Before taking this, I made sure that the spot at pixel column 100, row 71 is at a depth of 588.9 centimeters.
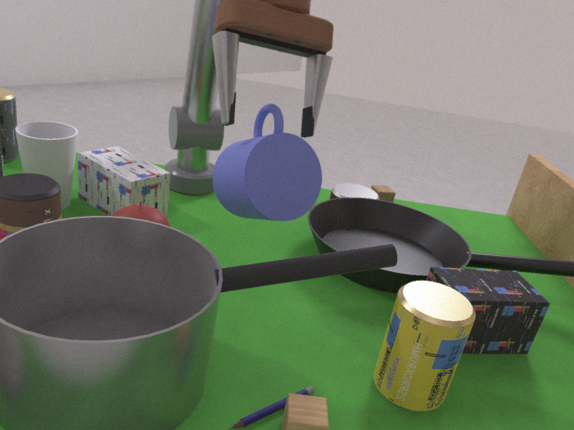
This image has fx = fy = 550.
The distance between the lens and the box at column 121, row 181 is 105.2 centimeters.
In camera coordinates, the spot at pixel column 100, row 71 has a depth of 588.9 centimeters.
